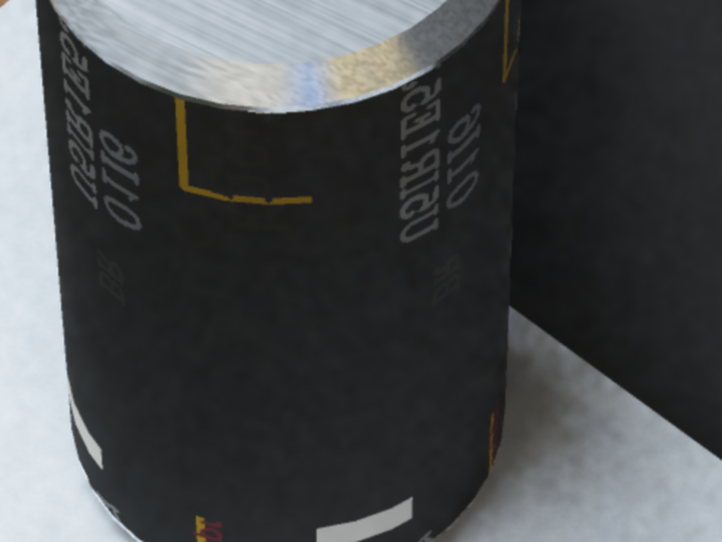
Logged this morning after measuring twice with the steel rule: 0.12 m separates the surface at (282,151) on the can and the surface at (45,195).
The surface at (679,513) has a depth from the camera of 0.627 m.
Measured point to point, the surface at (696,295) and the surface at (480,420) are 0.032 m apart.
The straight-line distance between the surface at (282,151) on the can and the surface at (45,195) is 0.12 m.
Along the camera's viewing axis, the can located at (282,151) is 0.543 m out.
